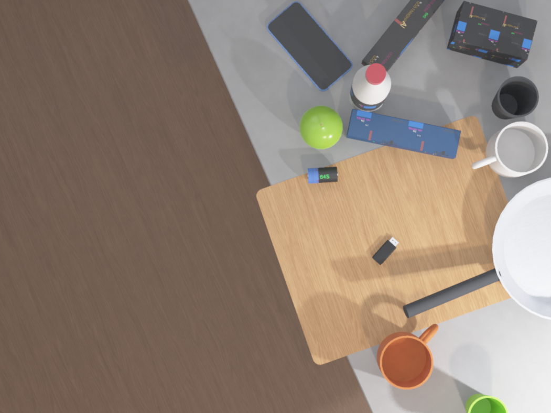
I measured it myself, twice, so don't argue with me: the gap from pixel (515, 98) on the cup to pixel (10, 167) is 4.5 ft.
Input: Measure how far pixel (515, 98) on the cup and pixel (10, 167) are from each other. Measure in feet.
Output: Straight line: 4.5 ft.
